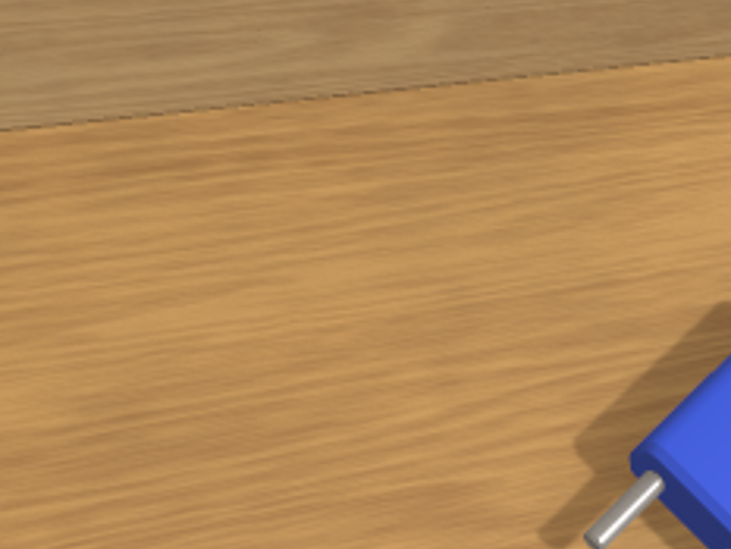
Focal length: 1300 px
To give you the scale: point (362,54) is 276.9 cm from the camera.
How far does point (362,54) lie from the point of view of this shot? 276.9 cm
